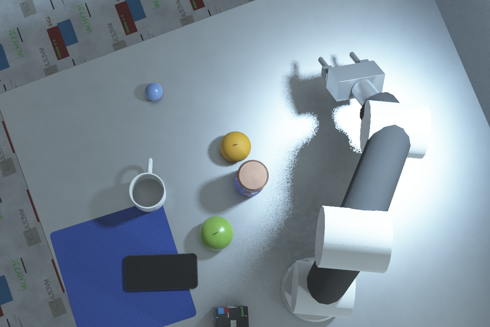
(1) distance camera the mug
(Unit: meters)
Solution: 2.06 meters.
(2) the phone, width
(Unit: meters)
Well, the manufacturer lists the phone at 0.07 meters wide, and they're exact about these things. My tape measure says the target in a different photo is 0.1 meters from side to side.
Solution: 0.07 meters.
